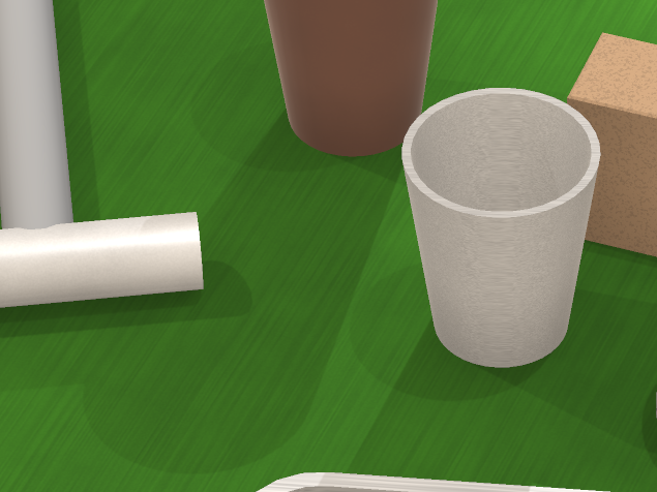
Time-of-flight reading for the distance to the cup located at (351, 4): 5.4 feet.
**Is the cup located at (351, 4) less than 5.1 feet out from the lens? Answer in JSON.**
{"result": false}

